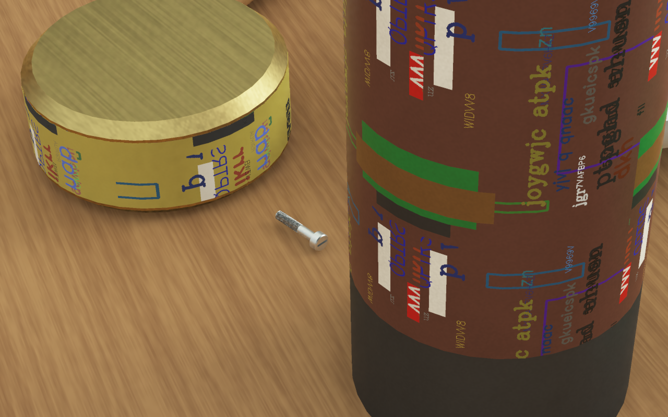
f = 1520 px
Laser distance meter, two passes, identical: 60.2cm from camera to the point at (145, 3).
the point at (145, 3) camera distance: 60.2cm
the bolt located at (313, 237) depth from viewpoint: 54.3cm
